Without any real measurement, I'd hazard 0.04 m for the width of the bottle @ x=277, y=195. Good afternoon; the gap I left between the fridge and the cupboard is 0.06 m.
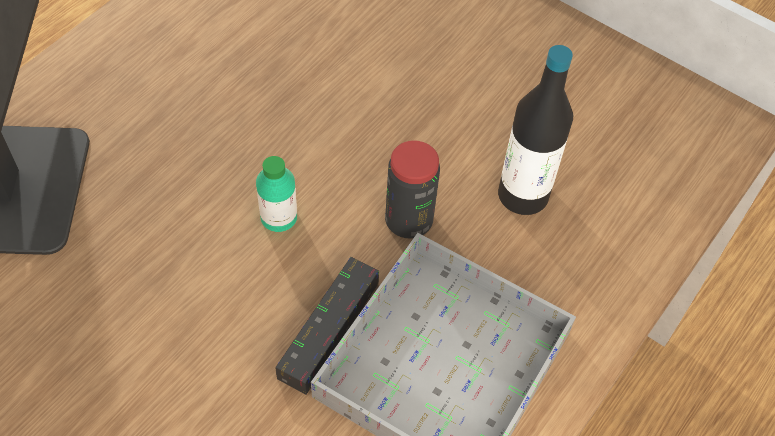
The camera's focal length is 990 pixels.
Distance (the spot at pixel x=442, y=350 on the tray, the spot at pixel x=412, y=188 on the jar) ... 0.22 m
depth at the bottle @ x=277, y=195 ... 1.34 m
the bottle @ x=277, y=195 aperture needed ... 0.05 m
